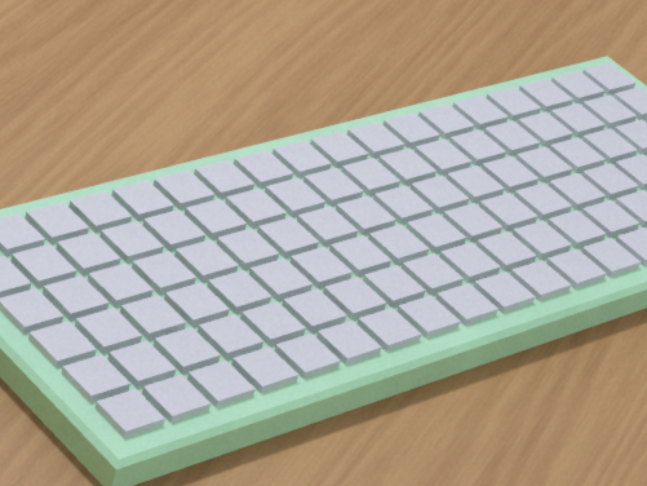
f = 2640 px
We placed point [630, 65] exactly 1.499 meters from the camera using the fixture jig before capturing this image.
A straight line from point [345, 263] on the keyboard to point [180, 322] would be 0.107 meters long.
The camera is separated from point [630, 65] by 1.499 meters.
